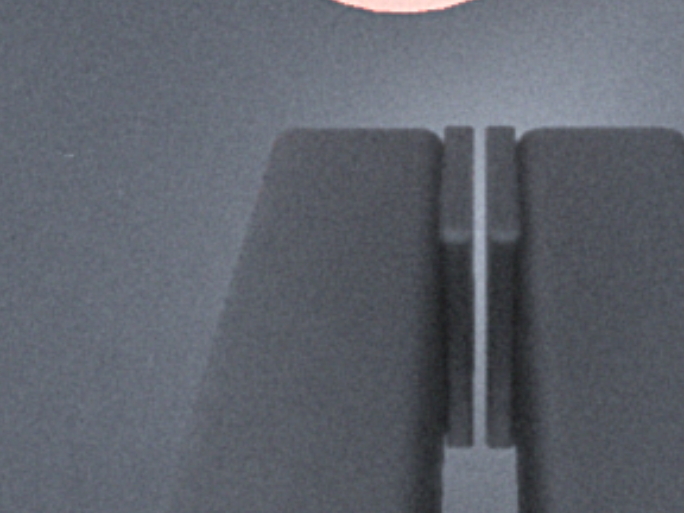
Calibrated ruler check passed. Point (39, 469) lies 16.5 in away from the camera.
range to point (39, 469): 16.5 in
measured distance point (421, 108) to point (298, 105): 1.7 in
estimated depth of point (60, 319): 15.3 in
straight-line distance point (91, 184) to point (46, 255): 1.5 in
